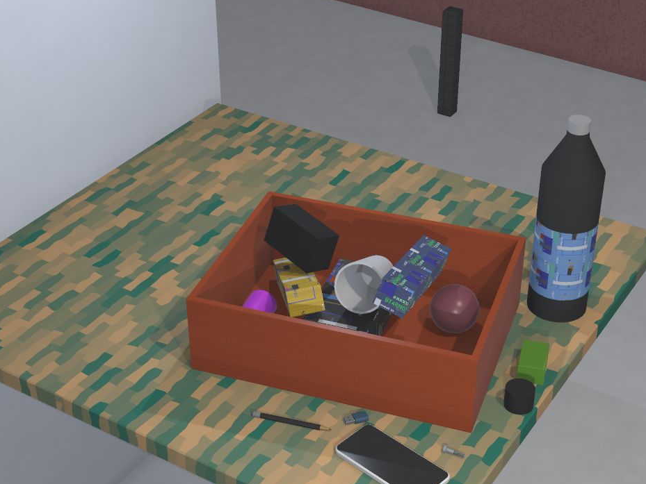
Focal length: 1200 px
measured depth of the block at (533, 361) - 1.65 m.
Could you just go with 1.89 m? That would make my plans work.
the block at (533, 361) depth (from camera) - 1.65 m.
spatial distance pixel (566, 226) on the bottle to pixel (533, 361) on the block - 0.19 m.
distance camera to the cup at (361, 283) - 1.72 m.
